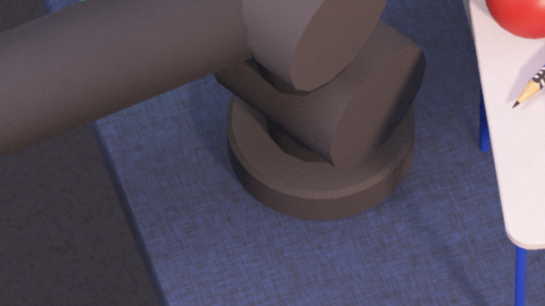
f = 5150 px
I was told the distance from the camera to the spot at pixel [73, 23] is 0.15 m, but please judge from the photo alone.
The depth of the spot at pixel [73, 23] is 3.42 m.
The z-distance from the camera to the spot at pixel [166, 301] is 3.61 m.
